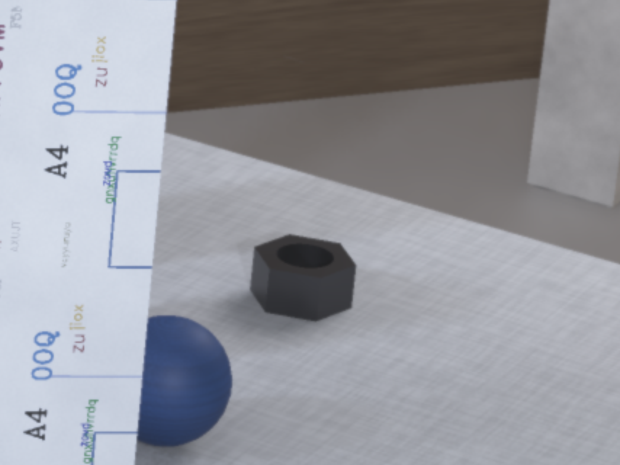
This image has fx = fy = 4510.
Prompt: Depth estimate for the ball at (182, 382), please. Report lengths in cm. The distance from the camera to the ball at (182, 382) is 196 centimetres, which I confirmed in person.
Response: Depth: 196 centimetres.

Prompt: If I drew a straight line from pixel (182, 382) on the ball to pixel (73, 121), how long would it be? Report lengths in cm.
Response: It comes to 32 centimetres.

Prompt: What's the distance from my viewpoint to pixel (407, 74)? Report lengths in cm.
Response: The camera is 566 centimetres from pixel (407, 74).

